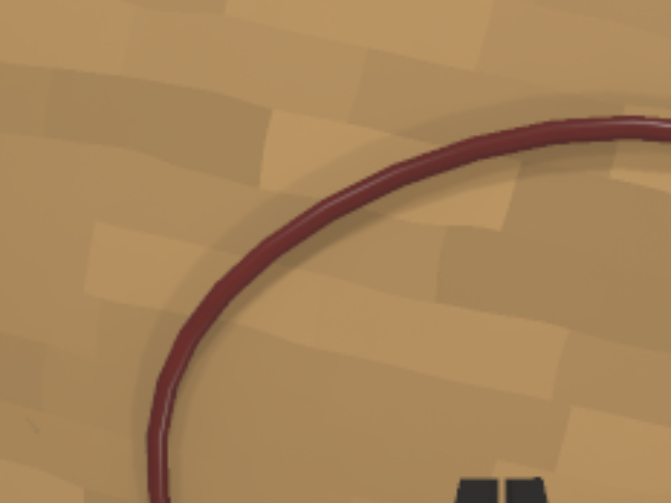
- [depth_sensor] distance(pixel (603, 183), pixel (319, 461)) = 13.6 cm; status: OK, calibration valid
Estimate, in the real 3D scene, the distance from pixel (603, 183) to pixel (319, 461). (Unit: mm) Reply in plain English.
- No need to estimate: it's 136 mm.
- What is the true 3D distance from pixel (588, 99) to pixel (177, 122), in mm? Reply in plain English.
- It comes to 135 mm.
